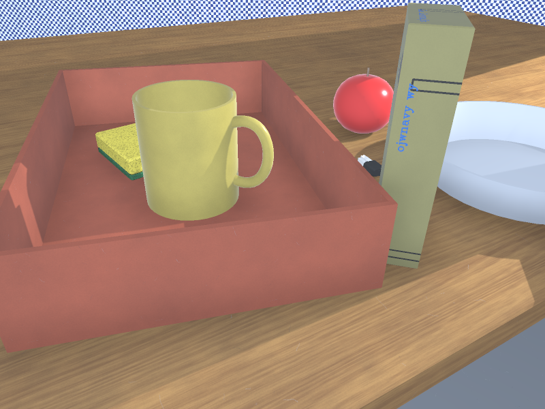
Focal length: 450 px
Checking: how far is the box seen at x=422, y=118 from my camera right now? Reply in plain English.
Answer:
The distance between the lens and the box seen at x=422, y=118 is 30.3 cm.
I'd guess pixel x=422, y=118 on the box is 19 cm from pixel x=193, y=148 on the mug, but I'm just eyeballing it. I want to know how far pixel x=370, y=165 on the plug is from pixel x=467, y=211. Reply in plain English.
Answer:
The straight-line distance between pixel x=370, y=165 on the plug and pixel x=467, y=211 is 11 cm.
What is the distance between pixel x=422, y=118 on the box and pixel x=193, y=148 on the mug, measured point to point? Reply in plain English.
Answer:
The 3D distance between pixel x=422, y=118 on the box and pixel x=193, y=148 on the mug comes to 18.1 cm.
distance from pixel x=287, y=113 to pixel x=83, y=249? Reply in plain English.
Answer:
Straight-line distance, pixel x=287, y=113 to pixel x=83, y=249: 31.6 cm.
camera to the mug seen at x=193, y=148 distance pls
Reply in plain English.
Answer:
The camera sees the mug seen at x=193, y=148 at a depth of 37.7 cm.
